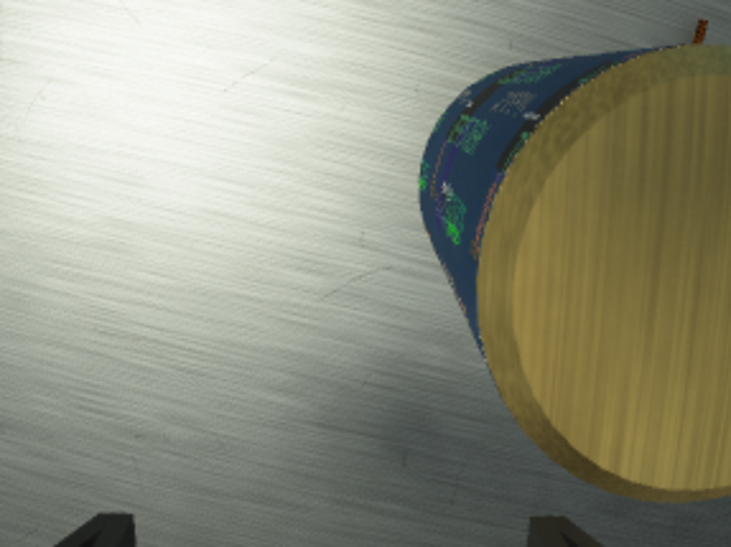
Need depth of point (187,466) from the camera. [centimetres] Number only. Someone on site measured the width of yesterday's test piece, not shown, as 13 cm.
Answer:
25
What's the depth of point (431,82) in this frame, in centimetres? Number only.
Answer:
22
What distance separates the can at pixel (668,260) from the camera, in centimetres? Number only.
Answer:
11
